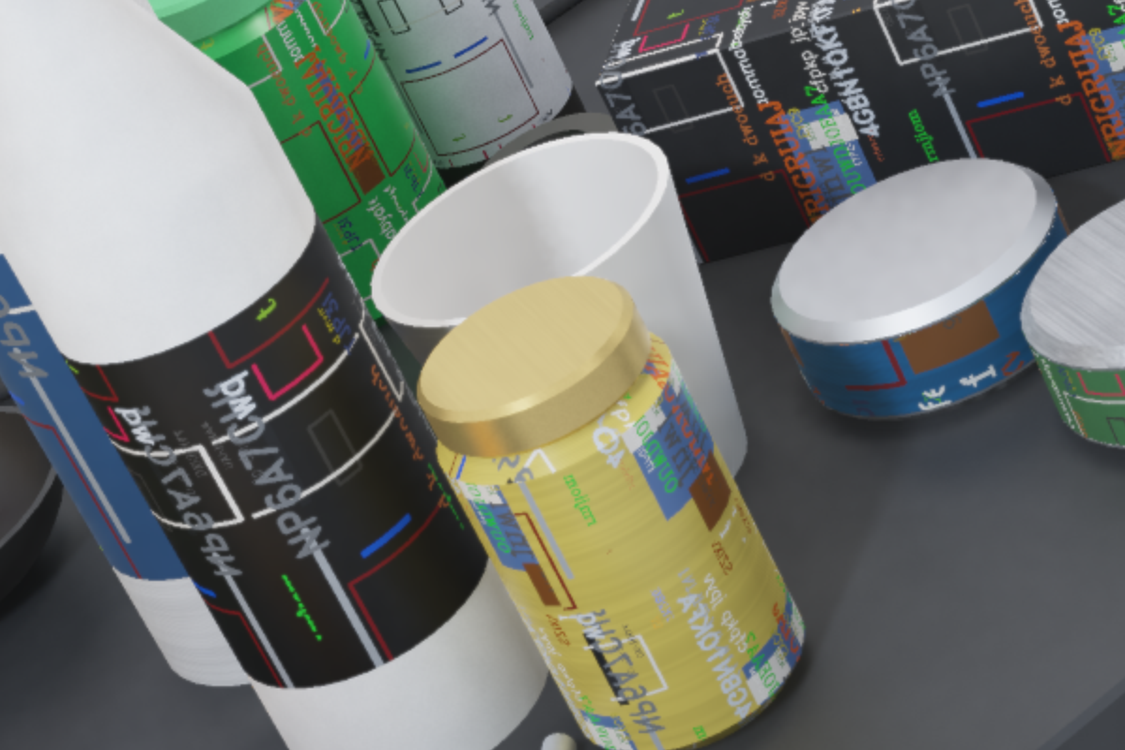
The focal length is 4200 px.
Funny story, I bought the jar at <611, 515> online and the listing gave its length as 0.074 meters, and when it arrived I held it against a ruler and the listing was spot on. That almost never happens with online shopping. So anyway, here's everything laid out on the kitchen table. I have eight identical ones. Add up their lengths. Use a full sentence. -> That comes to 0.592 meters.
